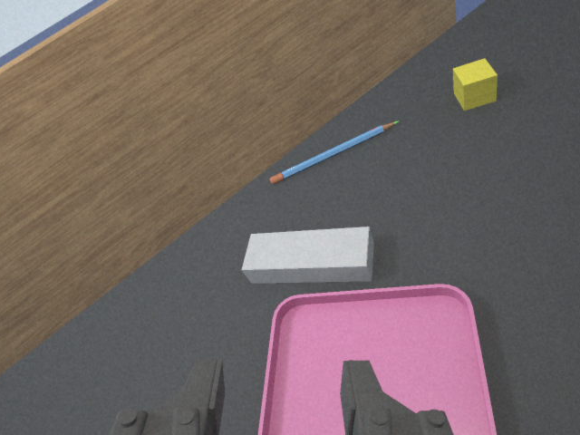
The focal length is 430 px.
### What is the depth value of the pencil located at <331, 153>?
Estimated at 15.6 inches.

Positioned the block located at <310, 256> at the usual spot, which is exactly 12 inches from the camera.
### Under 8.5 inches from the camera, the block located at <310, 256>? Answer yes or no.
no

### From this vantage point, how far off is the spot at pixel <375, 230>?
12.9 inches from the camera.

